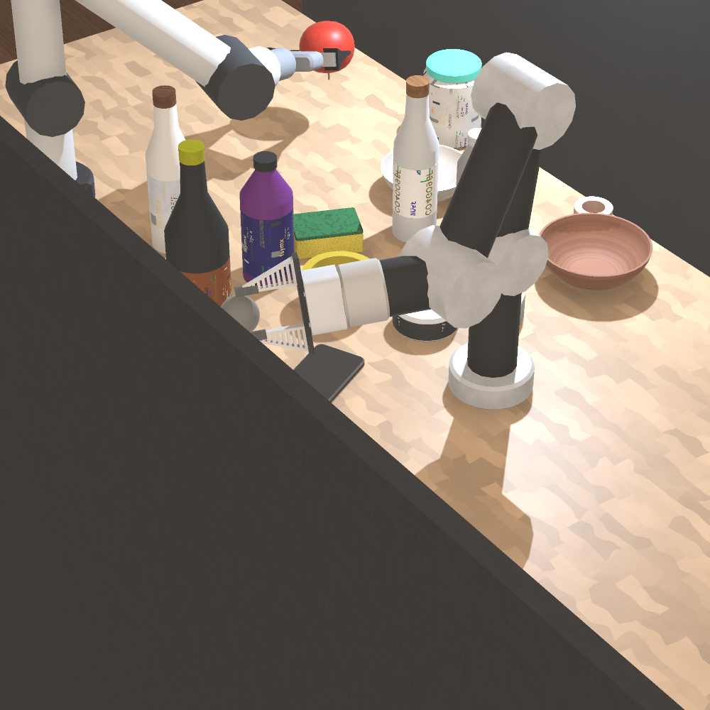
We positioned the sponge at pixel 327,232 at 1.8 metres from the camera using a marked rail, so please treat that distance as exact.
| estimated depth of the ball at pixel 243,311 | 1.4 metres. |
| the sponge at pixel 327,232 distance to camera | 1.8 metres. |
